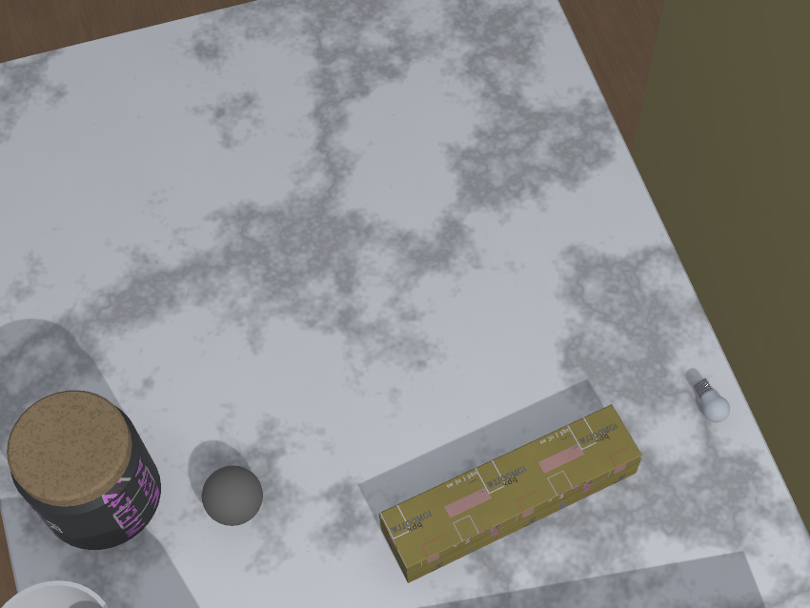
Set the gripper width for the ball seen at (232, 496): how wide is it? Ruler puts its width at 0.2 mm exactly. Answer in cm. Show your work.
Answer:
0.2 mm can't be right, so I'll go by the picture.
Depth ≈ 91.9 cm
Edges: (211, 516), (254, 473)
Span in pixels = √((254 − 211)² + (516 − 473)²) = 61 px
Focal length ≈ 1310 px
Physical span = depth × span in pixels / focal length = 91.9 × 61 / 1310 = 4.3 cm
